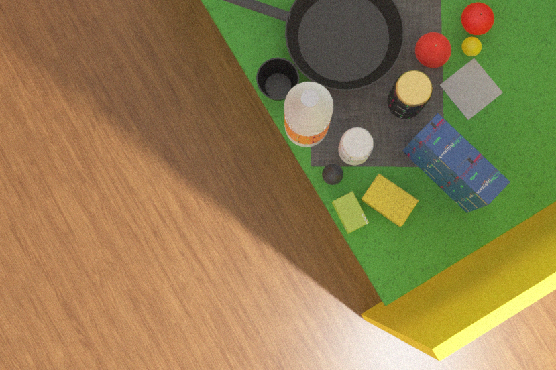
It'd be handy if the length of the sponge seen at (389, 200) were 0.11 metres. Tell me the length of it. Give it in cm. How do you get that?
Distance from the camera ≈ 195.8 cm
Edge pixels: (370, 187), (409, 213)
Apparent span = √((409 − 370)² + (213 − 187)²) = 47 px
Focal length ≈ 1000 px
Real span = distance from the camera × apparent span ÷ focal length = 195.8 × 47 ÷ 1000 = 9.2 cm
